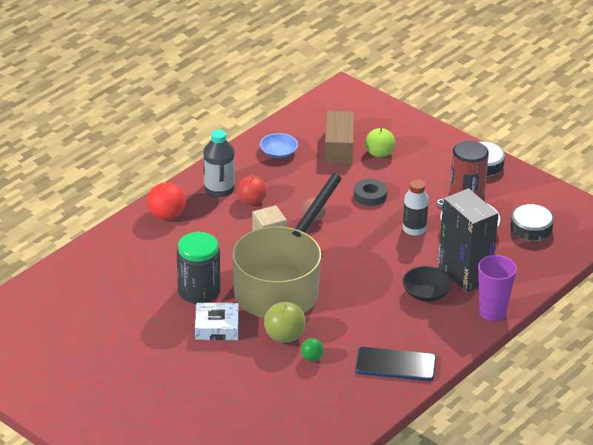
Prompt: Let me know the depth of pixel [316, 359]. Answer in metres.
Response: 3.53 metres

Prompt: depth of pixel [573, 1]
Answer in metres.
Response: 5.74 metres

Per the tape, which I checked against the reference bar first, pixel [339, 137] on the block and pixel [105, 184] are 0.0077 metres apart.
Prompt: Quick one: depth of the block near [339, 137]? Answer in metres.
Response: 4.02 metres

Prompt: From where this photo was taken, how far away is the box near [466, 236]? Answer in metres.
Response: 3.64 metres

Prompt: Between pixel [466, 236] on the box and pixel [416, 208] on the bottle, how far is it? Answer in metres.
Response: 0.2 metres

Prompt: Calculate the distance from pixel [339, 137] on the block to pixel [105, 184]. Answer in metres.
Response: Roughly 1.14 metres. The 0.0077 metres figure must have the wrong number or unit.

